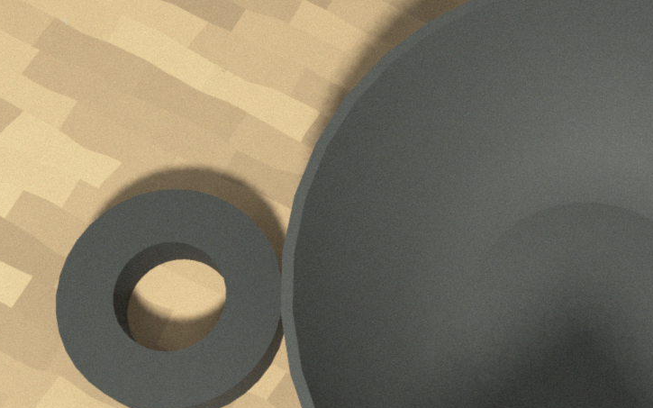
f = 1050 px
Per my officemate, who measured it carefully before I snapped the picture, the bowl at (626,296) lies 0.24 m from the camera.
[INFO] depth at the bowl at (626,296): 0.24 m.
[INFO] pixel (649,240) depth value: 0.244 m.
